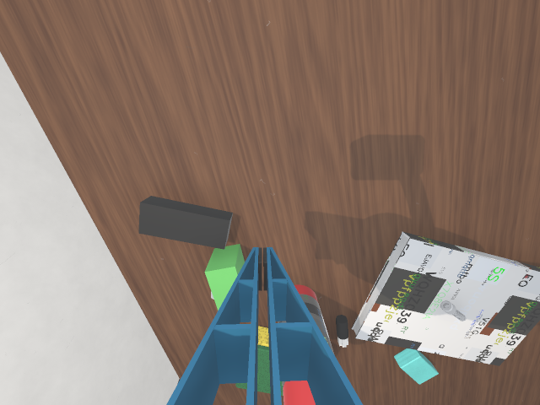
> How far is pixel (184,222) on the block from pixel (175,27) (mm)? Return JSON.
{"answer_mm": 162}
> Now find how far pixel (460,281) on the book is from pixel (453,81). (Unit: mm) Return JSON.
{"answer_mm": 211}
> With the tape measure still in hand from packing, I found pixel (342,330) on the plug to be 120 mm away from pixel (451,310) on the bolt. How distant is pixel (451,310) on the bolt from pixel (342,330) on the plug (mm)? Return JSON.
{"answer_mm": 120}
